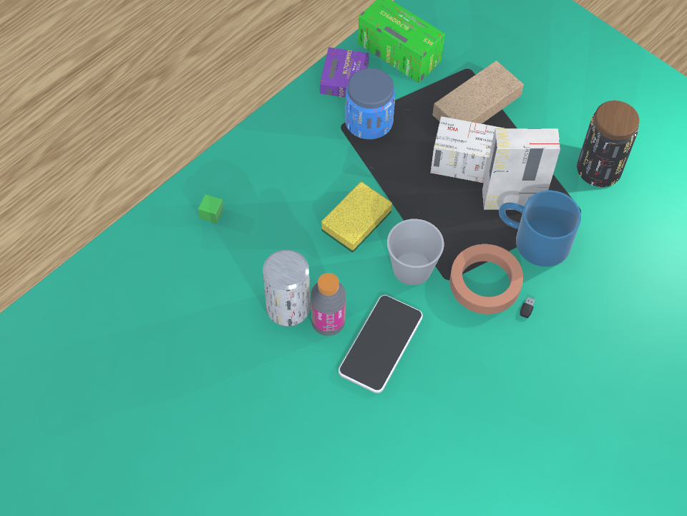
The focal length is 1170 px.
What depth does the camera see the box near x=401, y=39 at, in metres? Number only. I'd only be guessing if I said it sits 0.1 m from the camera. 1.95
